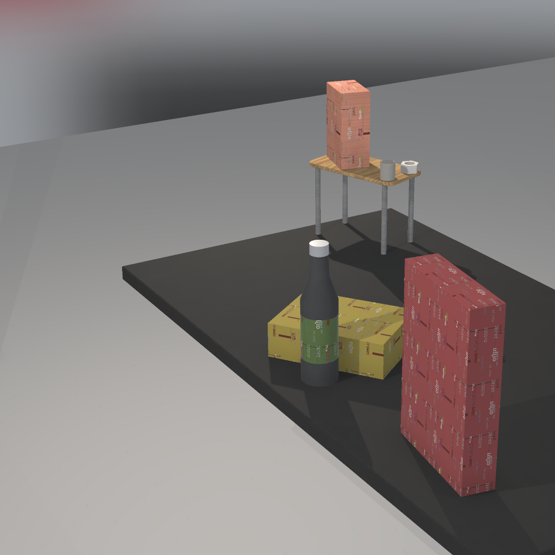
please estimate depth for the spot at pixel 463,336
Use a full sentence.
The z-distance from the camera to the spot at pixel 463,336 is 157cm.
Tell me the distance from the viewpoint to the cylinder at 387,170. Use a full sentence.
The z-distance from the camera to the cylinder at 387,170 is 239cm.
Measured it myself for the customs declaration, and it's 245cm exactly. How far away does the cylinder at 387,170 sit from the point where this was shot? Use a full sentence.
Seen from the camera, the cylinder at 387,170 lies at a depth of 245cm.
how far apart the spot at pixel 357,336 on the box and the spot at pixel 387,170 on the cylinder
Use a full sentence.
The distance from the spot at pixel 357,336 on the box to the spot at pixel 387,170 on the cylinder is 53cm.
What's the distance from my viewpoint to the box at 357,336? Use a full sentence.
The range from the camera to the box at 357,336 is 202cm.
